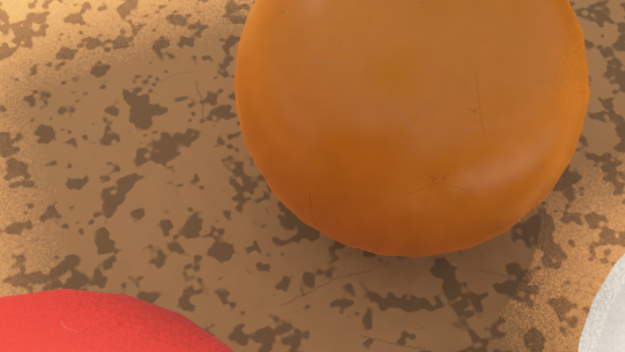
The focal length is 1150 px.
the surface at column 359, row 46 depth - 0.193 m.
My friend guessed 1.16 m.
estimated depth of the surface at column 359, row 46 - 0.193 m.
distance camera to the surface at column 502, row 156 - 0.196 m.
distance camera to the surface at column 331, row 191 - 0.202 m.
